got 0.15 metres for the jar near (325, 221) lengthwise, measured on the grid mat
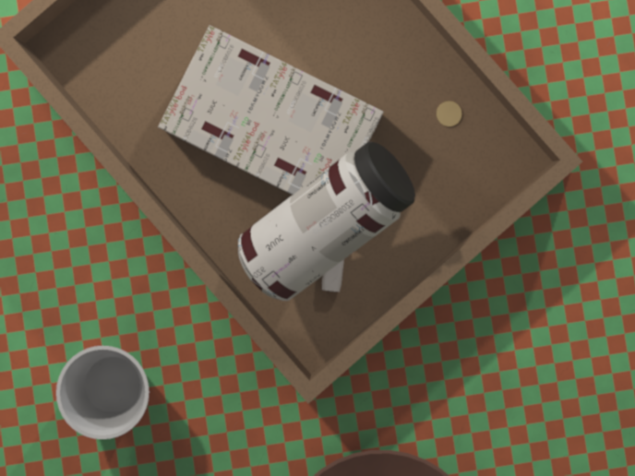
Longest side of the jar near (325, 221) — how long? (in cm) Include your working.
Actual size = 15.0 cm (as stated)
There's nothing to calculate: the length is 15.0 cm.
